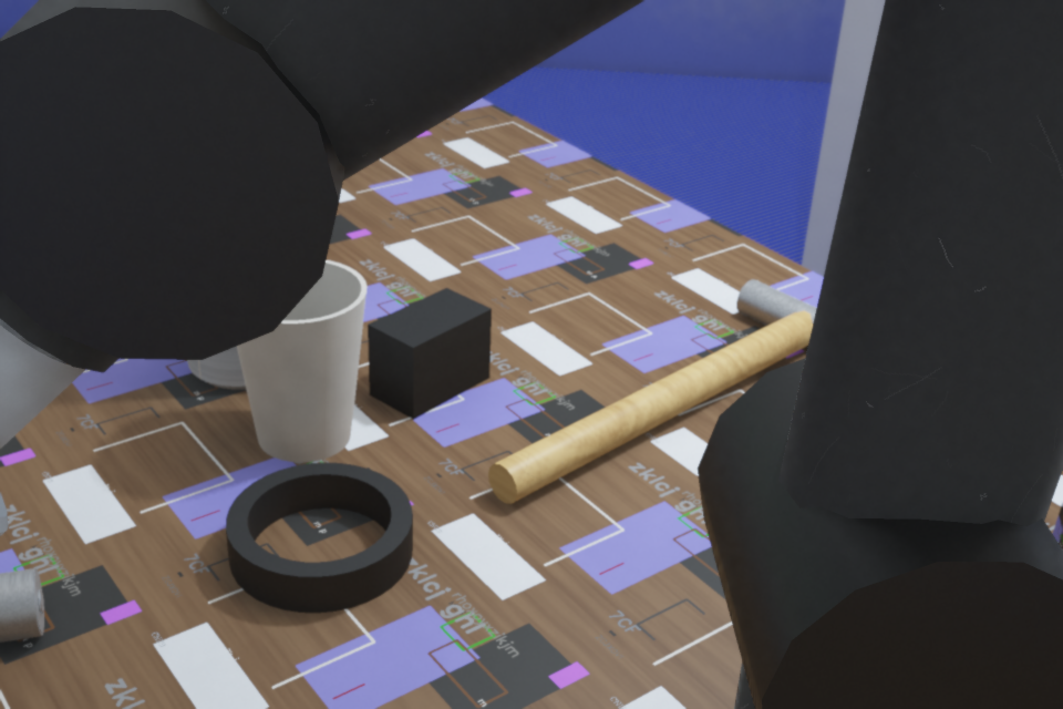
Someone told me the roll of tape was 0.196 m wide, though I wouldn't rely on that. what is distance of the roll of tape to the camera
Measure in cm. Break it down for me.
Physical size ~ 9.6 cm
Edge pixels: (227, 537), (412, 537)
Size in the image = 412 - 227 = 185 px
Focal length ~ 1290 px
Distance from the camera = focal length * physical size / size in the image = 1290 * 9.6 / 185 = 66.9 cm
